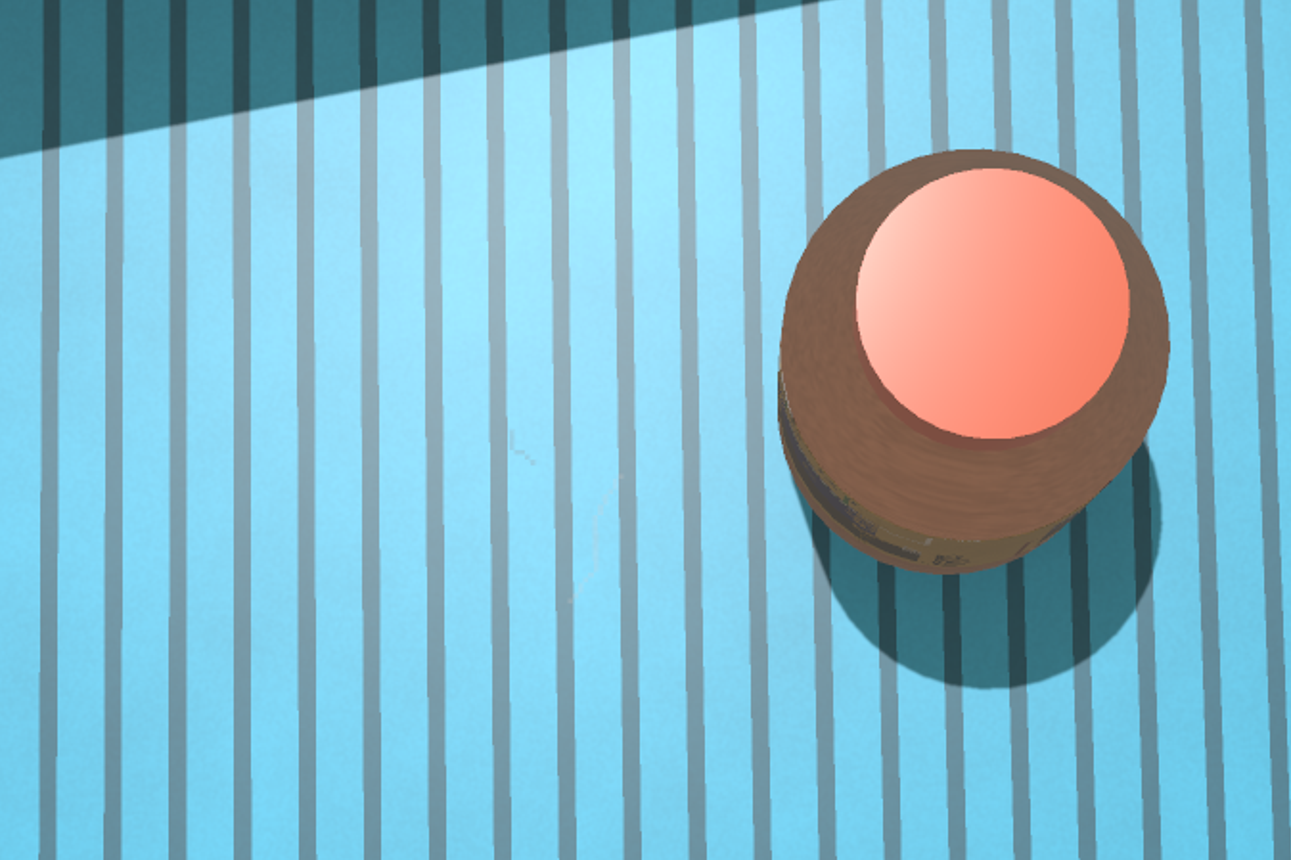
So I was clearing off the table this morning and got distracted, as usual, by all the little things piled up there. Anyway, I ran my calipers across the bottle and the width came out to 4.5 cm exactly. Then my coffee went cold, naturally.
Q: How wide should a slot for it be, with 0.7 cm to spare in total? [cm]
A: 5.2 cm
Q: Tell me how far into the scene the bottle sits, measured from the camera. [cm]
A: approximately 39.4 cm
